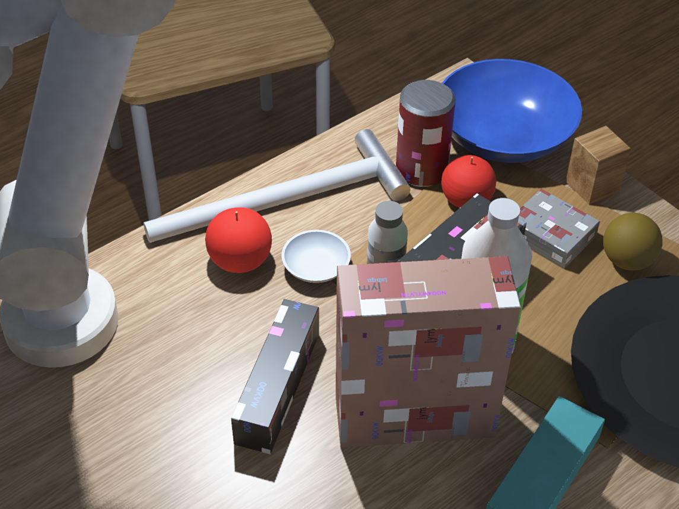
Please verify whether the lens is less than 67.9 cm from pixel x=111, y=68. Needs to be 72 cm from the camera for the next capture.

No.

